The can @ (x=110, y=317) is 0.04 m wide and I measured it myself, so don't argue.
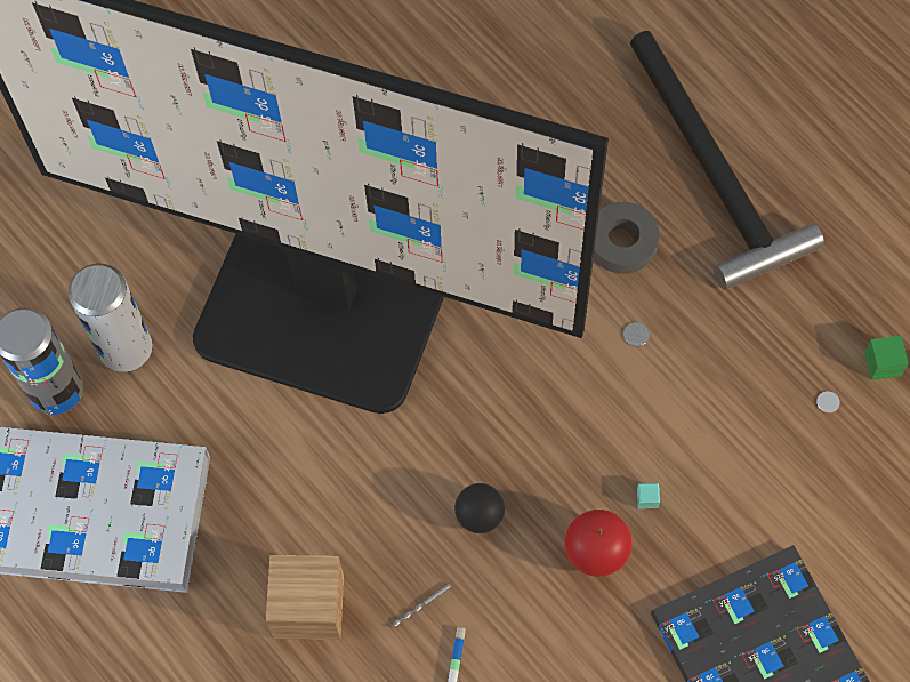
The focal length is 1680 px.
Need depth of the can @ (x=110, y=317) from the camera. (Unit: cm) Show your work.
Physical size ≈ 4.0 cm, as given
Opposite edges: (86, 330), (136, 305)
Apparent size = √((136 − 86)² + (330 − 305)²) = 56 px
Distance = focal length × physical size ÷ apparent size = 1680 × 4.0 ÷ 56 = 120.0 cm
